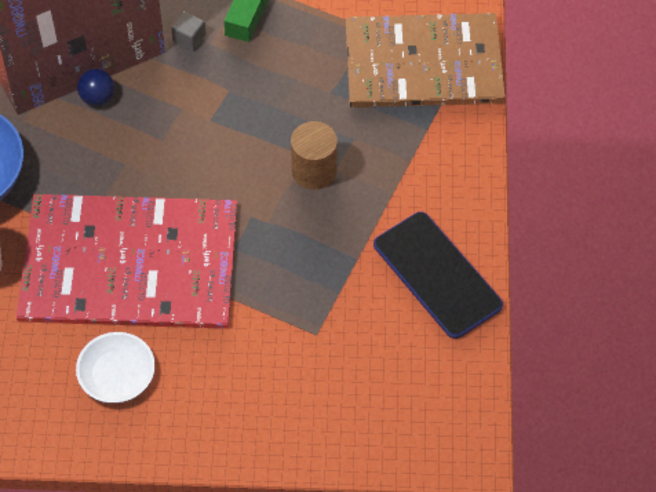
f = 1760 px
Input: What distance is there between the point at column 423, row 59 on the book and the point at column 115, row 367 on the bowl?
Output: About 0.52 m
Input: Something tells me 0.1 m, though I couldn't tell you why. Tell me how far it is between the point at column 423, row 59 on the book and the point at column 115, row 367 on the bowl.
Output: About 0.52 m
